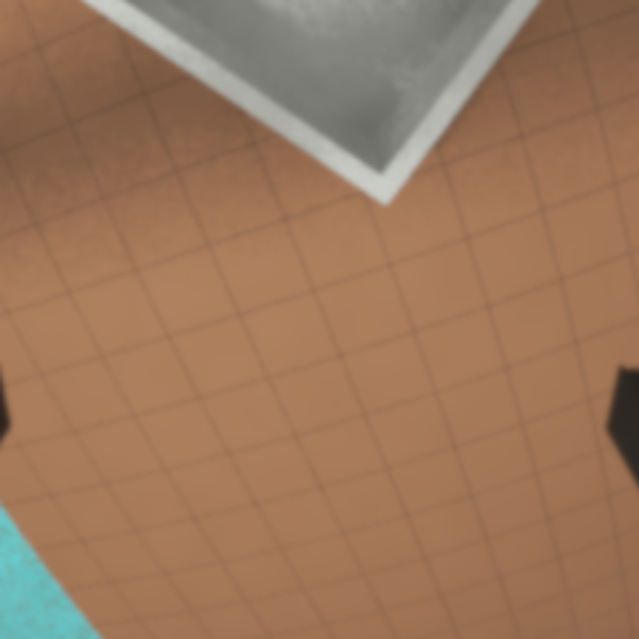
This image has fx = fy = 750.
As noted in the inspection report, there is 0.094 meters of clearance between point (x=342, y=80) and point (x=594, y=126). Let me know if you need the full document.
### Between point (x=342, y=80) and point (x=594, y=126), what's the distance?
0.094 meters.

